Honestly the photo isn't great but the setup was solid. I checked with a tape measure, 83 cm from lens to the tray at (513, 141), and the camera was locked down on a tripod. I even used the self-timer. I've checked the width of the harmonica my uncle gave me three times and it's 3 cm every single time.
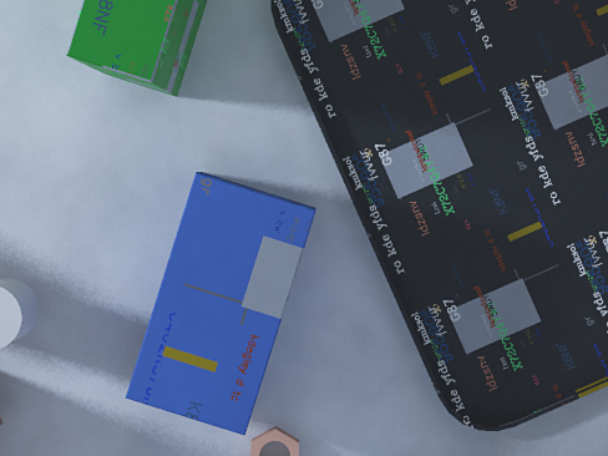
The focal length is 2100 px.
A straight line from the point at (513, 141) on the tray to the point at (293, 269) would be 11 cm long.
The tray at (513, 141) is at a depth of 83 cm.
